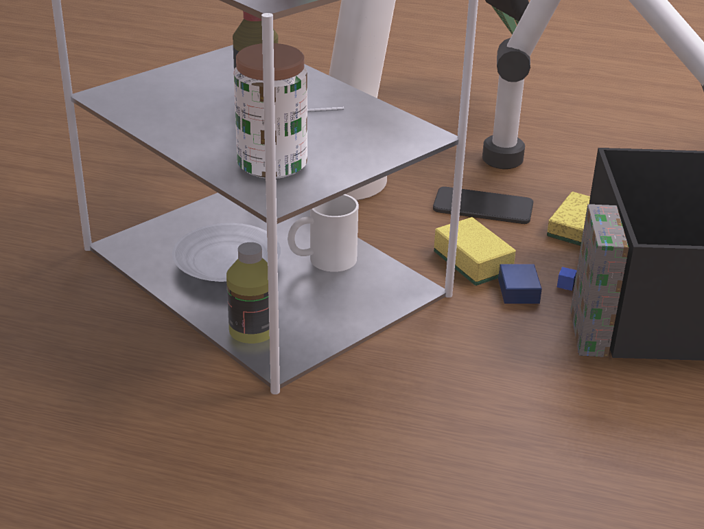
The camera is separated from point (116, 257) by 157cm.
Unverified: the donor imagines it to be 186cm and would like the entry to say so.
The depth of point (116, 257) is 157cm.
